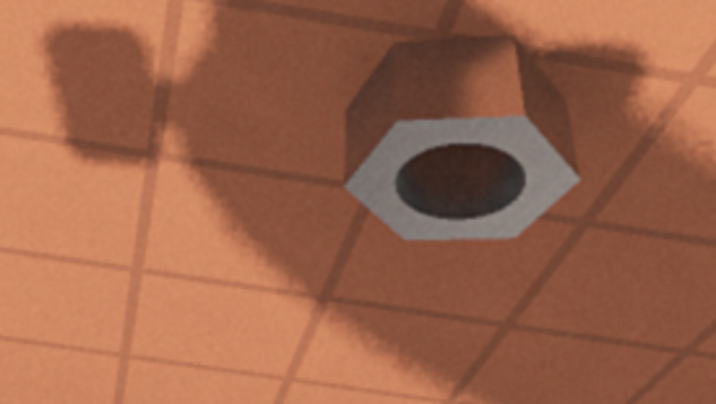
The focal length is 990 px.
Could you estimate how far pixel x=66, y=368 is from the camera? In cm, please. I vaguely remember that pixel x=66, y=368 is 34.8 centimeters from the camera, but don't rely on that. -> 30.9 centimeters
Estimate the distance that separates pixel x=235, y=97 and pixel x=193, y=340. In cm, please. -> 11 centimeters
